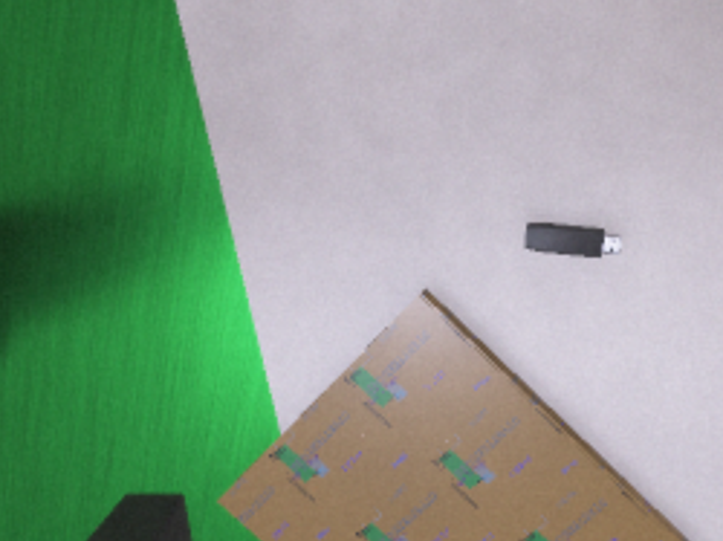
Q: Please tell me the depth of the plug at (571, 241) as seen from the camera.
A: around 34 cm
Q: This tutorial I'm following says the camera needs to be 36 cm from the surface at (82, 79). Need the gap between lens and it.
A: around 39 cm
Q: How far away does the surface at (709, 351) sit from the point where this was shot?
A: around 34 cm
